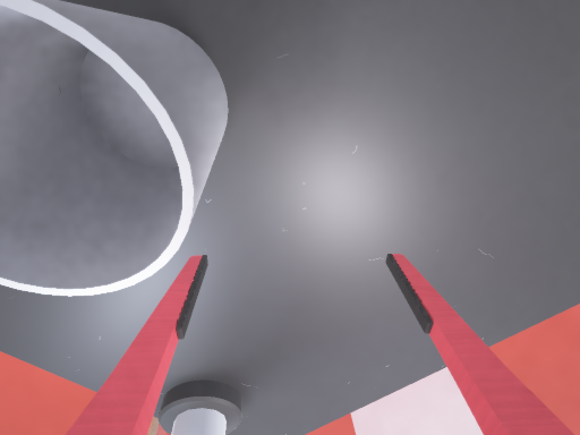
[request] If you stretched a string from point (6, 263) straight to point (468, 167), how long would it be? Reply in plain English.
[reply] They're about 26.1 cm apart.
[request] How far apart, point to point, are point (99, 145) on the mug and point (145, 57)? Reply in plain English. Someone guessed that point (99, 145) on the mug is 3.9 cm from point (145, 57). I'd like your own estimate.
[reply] Around 11.8 cm.
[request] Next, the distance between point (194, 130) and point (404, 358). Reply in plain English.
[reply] I'd say 34.6 cm.
